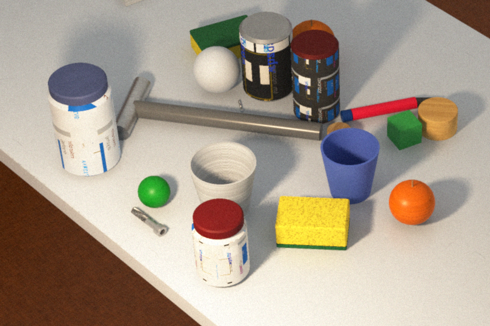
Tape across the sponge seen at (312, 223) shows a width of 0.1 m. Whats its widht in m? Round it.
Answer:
0.1 m.
